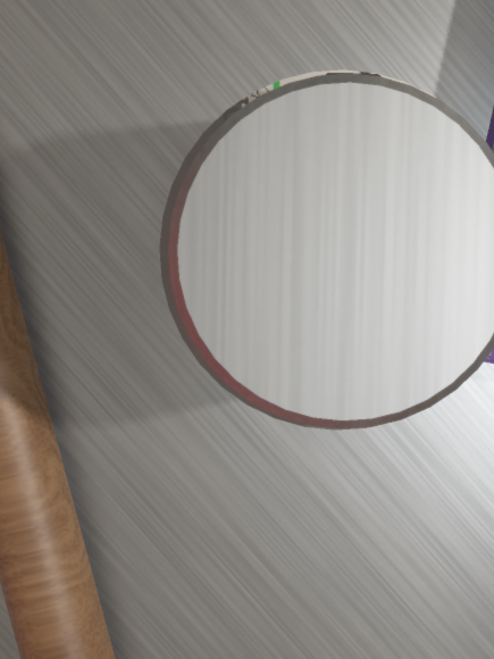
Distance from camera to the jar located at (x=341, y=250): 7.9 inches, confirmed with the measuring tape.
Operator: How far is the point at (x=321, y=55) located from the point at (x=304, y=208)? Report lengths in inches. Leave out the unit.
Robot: 3.9
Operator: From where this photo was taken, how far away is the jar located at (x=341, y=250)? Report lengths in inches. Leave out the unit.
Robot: 7.9
